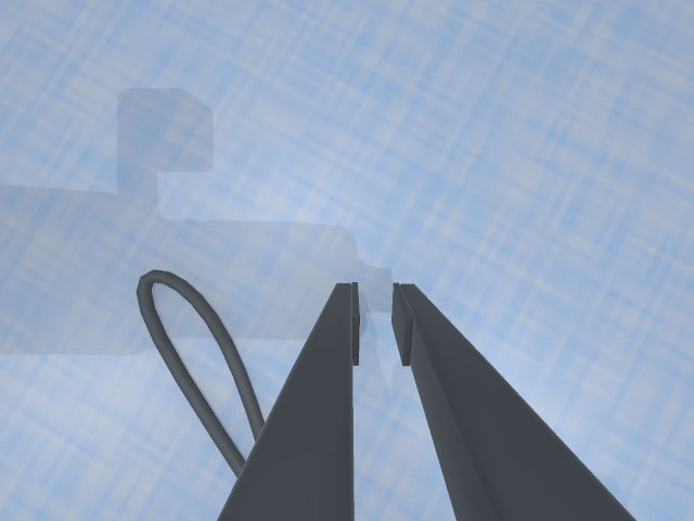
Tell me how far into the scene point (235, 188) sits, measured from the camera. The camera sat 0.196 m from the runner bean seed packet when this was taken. I'd say 0.149 m.
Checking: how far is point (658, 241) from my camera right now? That's 0.145 m.
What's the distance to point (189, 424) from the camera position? Around 0.141 m.
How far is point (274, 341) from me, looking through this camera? It's 0.144 m away.
